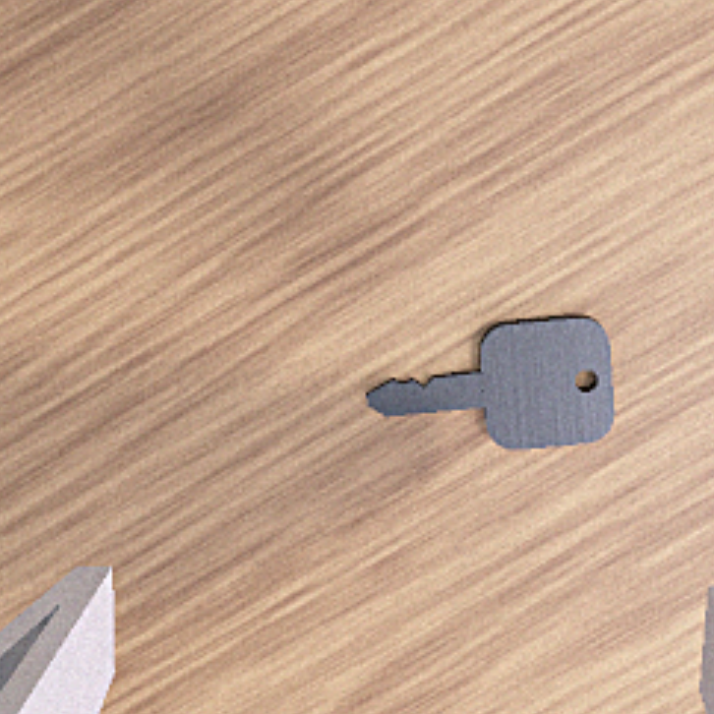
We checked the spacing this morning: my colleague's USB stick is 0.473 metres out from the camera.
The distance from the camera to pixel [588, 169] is 0.193 metres.
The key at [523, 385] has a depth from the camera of 0.2 metres.
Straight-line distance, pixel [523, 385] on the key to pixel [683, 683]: 0.064 metres.
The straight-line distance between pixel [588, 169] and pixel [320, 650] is 0.097 metres.
